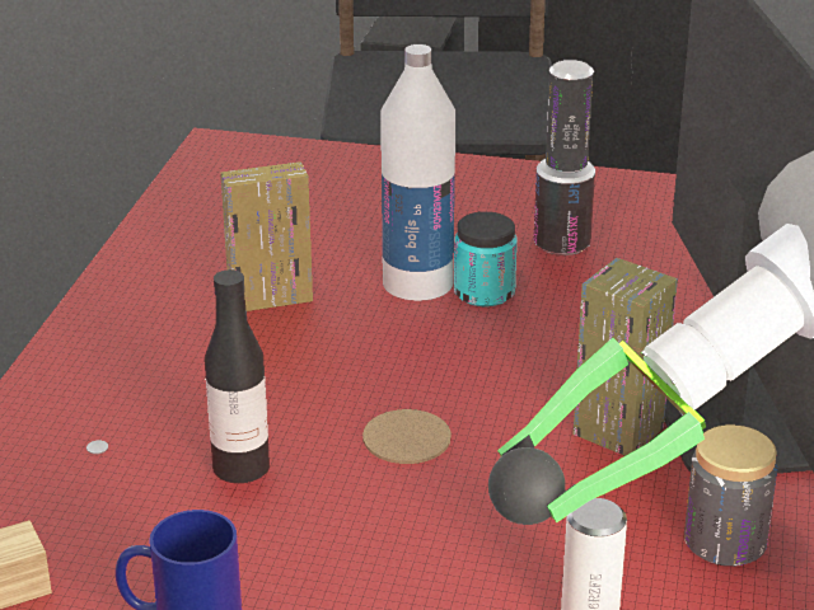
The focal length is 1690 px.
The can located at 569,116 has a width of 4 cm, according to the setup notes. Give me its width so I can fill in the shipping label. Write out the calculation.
Physical size ≈ 4.0 cm (your figure)
No estimate is needed, so the answer is 4.0 cm.
